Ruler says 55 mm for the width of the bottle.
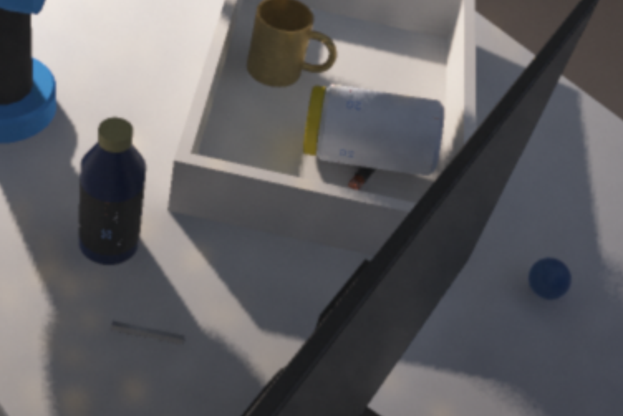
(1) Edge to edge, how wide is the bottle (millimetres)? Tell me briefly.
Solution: The bottle measures 55 mm across.
